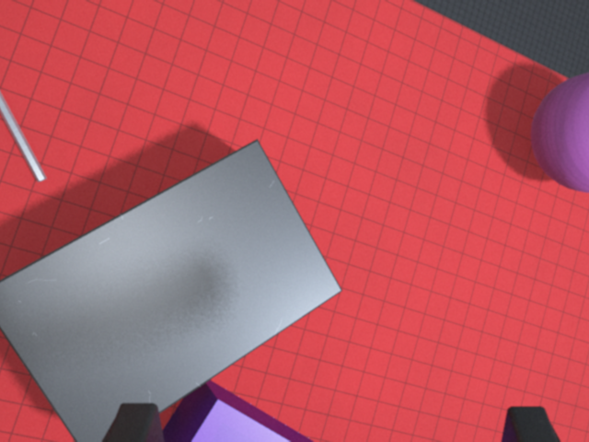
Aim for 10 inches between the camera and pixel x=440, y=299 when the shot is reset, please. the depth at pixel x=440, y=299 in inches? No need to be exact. Approximately 12 inches.
